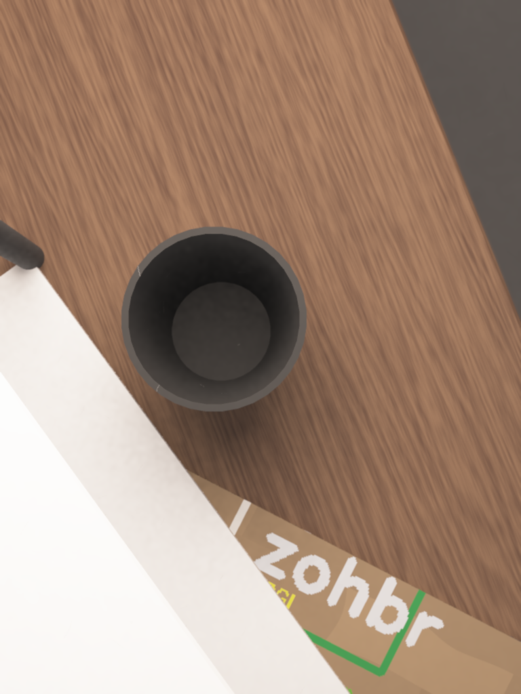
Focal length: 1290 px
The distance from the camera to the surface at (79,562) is 0.319 m.
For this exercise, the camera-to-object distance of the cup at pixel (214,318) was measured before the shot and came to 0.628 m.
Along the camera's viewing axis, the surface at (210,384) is 0.605 m out.
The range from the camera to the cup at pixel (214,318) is 0.628 m.
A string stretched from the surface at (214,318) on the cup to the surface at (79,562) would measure 0.317 m.
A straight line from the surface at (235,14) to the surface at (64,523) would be 0.383 m long.
